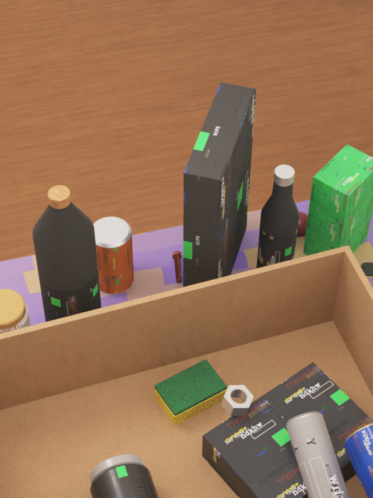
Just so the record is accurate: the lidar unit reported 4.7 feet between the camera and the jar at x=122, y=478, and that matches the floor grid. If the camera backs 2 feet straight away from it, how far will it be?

6.7 feet

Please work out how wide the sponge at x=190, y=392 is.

0.2 feet

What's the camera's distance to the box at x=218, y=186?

4.9 feet

